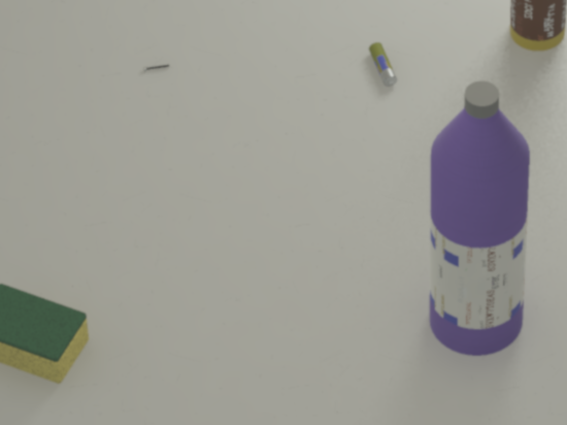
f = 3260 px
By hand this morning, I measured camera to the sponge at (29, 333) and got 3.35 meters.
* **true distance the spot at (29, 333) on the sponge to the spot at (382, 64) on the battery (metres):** 0.54
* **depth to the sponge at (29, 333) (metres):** 3.35
